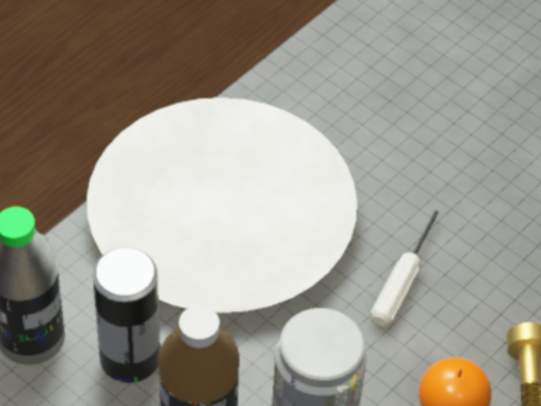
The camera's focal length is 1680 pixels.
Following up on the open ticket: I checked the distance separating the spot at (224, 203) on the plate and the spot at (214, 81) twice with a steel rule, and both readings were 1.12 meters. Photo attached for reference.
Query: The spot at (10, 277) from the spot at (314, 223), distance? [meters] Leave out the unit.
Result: 0.38
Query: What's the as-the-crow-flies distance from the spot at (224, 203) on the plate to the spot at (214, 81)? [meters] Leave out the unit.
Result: 1.12
